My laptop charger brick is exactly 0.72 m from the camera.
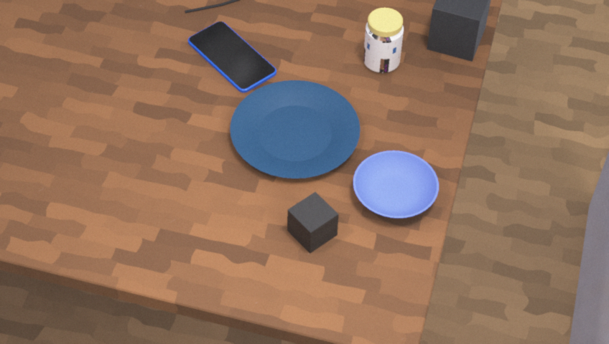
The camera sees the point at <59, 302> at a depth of 2.48 m.
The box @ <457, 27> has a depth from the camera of 1.79 m.
